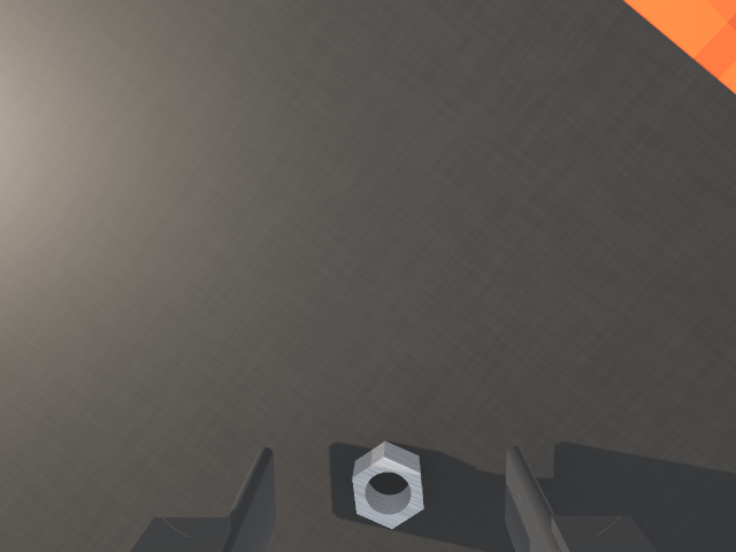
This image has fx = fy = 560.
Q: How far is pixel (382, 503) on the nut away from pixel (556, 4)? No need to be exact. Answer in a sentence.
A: Going straight from pixel (382, 503) on the nut to pixel (556, 4) covers 12 cm.
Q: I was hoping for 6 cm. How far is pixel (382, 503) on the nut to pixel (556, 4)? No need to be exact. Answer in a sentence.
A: Going straight from pixel (382, 503) on the nut to pixel (556, 4) covers 12 cm.
